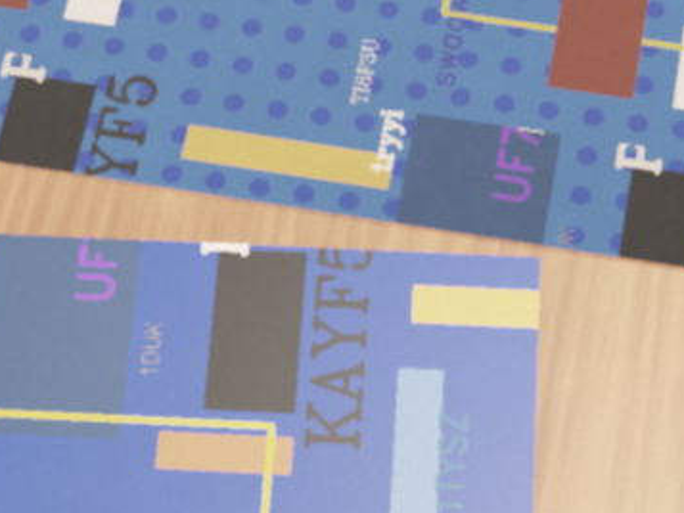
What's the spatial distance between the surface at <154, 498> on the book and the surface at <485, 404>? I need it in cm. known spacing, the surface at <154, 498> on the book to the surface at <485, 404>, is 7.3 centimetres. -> 7.3 centimetres
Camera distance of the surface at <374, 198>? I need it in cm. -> around 119.2 centimetres
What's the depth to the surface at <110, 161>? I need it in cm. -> around 120.7 centimetres
